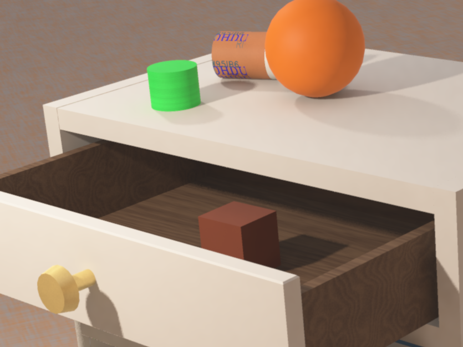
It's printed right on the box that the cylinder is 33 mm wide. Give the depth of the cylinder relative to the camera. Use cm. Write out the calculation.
Real span ≈ 3.3 cm, as given
Opposite edges: (149, 88), (198, 83)
Apparent span = √((198 − 149)² + (88 − 83)²) = 49 px
Focal length ≈ 1410 px
Distance from the camera = focal length × real span ÷ apparent span = 1410 × 3.3 ÷ 49 = 95.0 cm
